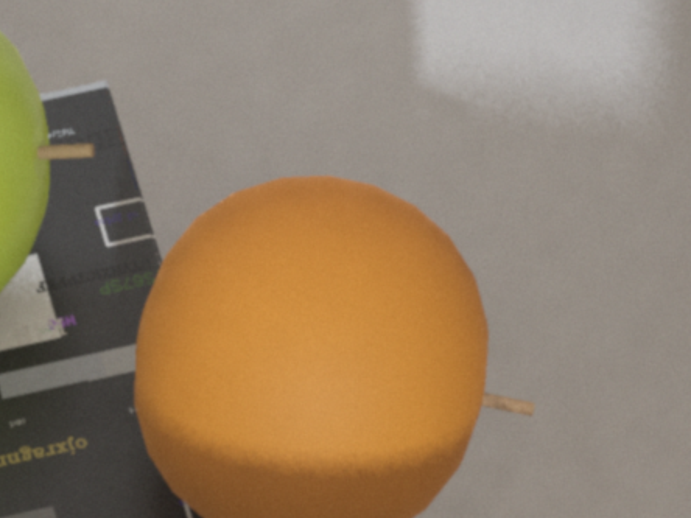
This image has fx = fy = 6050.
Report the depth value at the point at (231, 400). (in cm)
about 107.3 centimetres
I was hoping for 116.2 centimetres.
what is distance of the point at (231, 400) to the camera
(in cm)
about 107.3 centimetres
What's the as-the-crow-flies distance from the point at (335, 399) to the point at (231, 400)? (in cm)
about 1.9 centimetres
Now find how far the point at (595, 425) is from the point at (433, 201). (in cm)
about 6.2 centimetres
